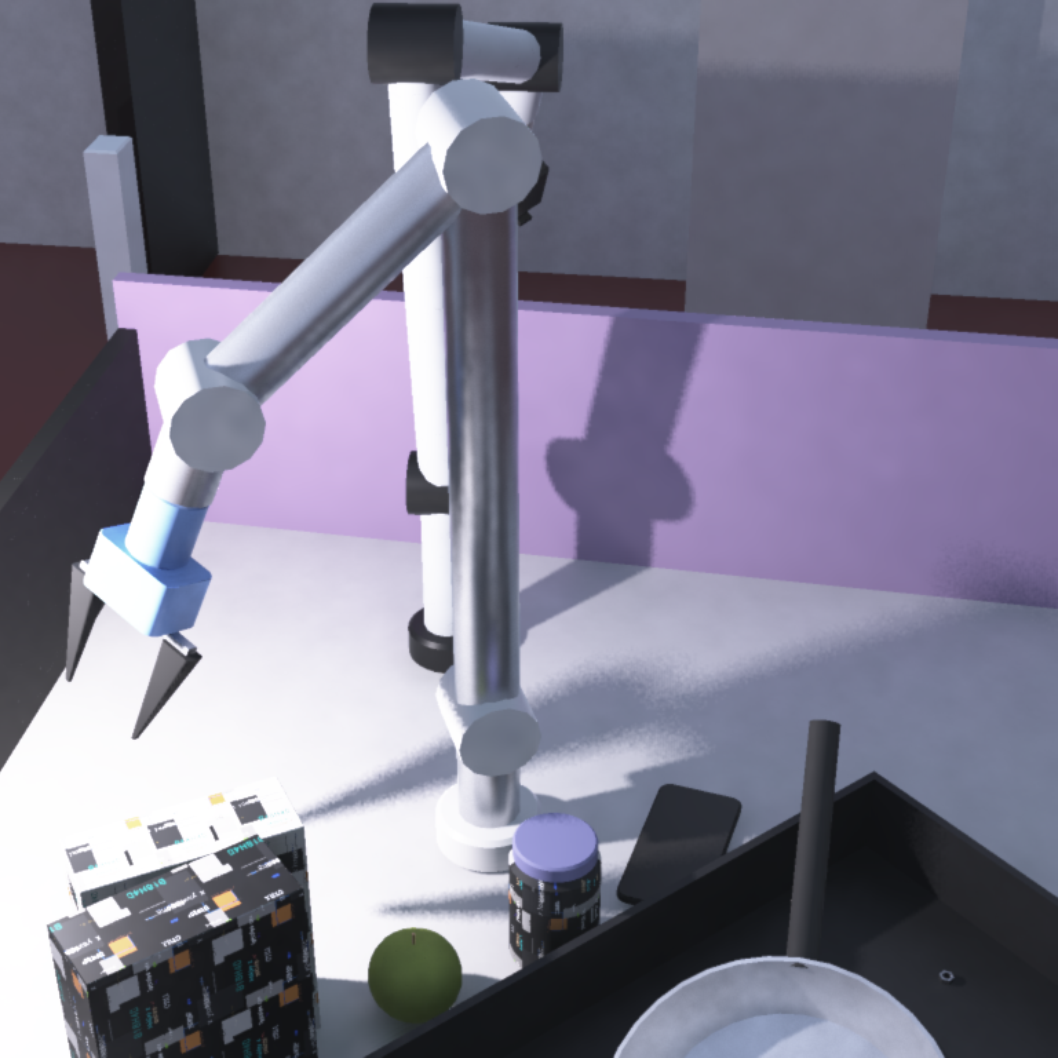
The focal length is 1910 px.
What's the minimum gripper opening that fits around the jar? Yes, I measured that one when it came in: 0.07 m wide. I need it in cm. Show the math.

Actual size ≈ 7.0 cm (from the question)
Answer: 7.0 cm
